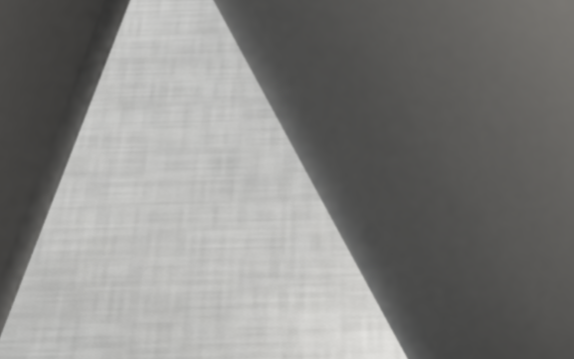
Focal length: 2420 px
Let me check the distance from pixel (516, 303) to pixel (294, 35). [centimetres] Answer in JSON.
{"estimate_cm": 3.6}
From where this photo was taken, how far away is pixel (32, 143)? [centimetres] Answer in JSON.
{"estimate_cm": 27.9}
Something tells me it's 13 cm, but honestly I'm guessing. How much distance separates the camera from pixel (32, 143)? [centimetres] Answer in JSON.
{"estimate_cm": 27.9}
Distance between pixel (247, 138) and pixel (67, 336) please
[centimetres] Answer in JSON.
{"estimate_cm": 10.8}
